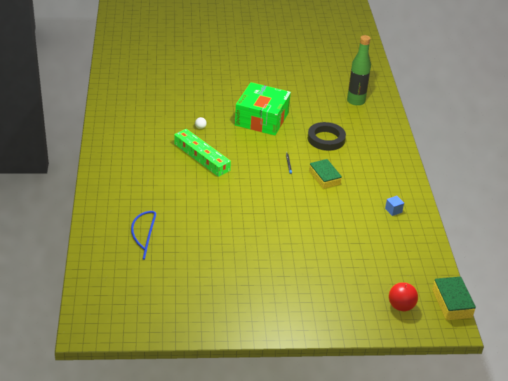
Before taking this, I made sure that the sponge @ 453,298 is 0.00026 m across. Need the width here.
I think there's been a mix-up: it looks like 0.08 m, not 0.00026 m.
